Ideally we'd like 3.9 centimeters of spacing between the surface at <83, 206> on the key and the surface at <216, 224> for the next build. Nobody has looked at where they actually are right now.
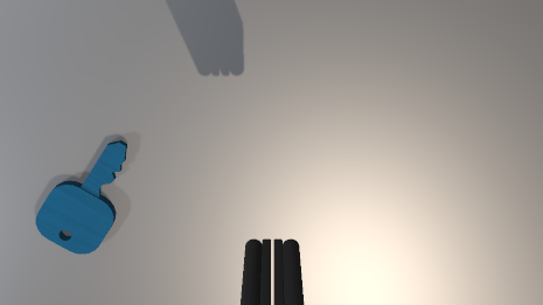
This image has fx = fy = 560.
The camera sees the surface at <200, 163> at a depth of 17.9 centimeters.
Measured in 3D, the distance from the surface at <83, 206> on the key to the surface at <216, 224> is 4.3 centimeters.
